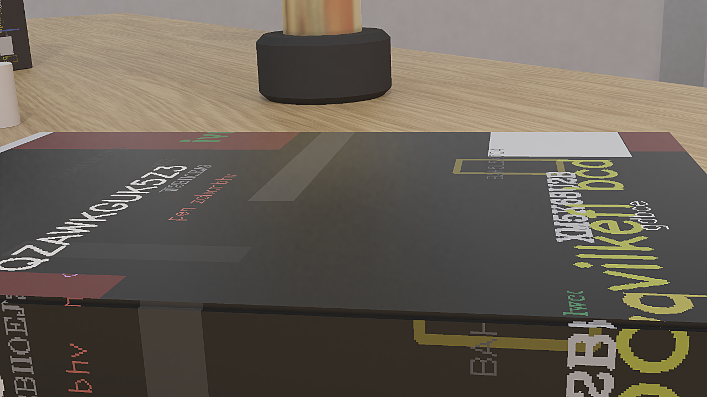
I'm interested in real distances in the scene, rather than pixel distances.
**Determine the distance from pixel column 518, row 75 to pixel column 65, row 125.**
270 millimeters

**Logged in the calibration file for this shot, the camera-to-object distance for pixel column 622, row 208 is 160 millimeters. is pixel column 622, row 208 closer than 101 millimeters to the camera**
nope

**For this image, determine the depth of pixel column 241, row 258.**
140 millimeters

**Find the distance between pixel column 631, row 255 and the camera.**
135 millimeters

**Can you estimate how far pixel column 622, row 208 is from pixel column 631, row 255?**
27 millimeters

